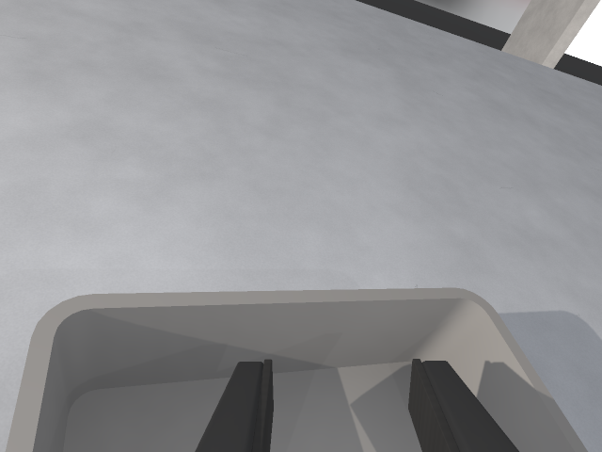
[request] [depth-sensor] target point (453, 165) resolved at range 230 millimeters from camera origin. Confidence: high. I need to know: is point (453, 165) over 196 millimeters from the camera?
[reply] yep
